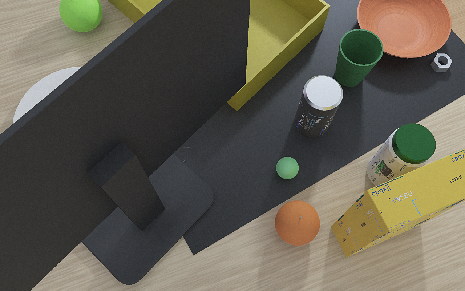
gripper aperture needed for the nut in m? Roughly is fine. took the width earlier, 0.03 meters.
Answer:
0.03
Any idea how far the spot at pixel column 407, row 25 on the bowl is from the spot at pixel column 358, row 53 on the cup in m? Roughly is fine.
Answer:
0.13
